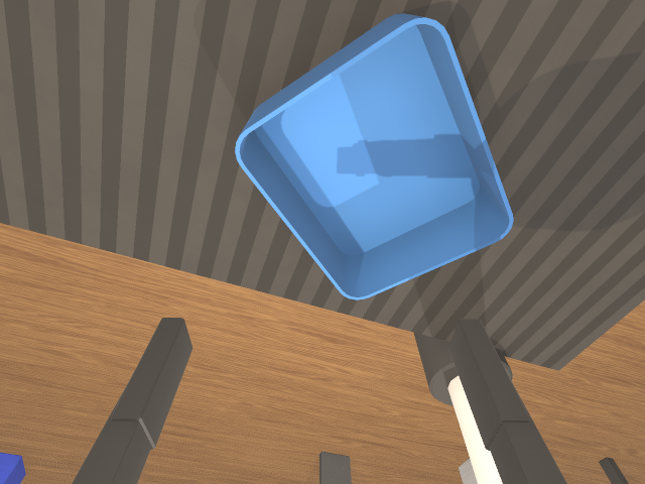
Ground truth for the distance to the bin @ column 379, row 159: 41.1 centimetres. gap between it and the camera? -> 41.1 centimetres.
